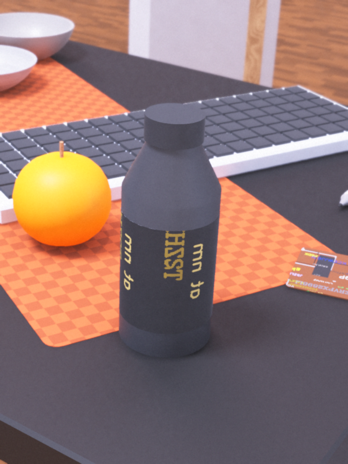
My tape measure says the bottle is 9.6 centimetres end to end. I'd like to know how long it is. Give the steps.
Real span ≈ 9.6 cm (your figure)
So the length is 9.6 cm.
